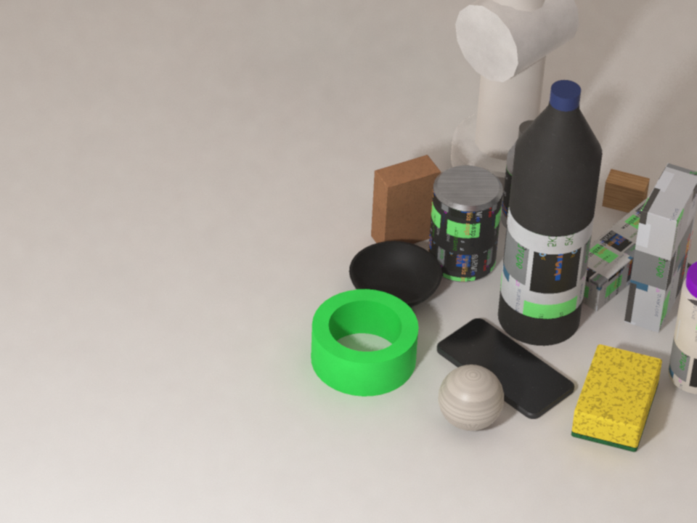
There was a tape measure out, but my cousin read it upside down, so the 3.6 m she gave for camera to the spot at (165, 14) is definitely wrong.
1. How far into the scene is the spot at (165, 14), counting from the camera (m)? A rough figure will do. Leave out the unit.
3.1
